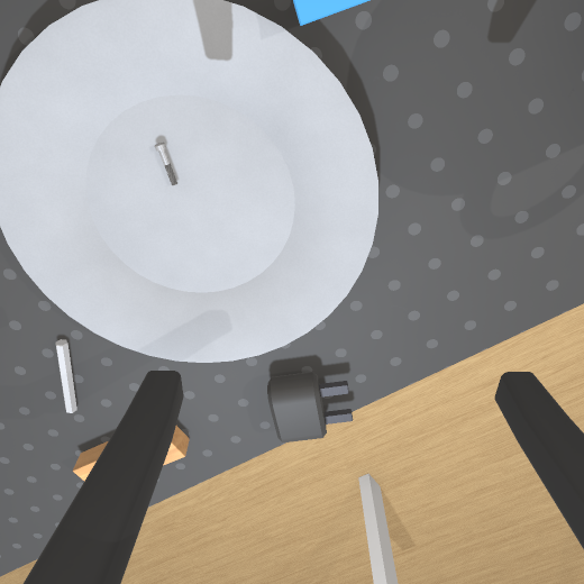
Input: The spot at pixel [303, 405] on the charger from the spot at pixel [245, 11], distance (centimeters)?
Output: About 19 centimetres
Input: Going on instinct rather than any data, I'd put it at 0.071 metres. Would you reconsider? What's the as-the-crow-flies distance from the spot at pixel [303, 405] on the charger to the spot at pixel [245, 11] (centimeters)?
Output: About 19 centimetres
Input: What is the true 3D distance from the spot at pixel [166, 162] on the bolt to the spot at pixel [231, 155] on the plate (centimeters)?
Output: About 2.8 centimetres
